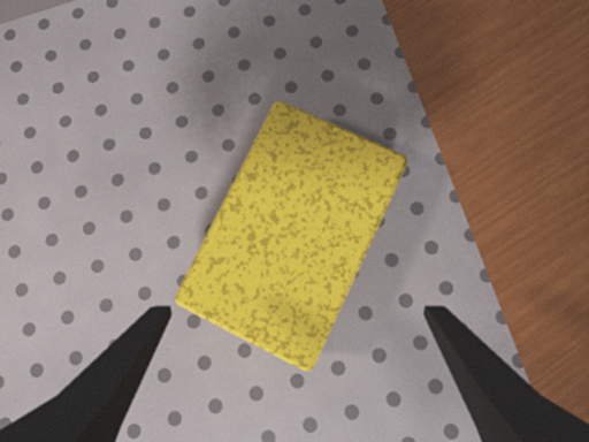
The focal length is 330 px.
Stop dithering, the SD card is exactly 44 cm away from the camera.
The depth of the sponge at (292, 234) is 14.8 cm.
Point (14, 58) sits 20.4 cm from the camera.
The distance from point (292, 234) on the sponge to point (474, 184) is 10.8 cm.
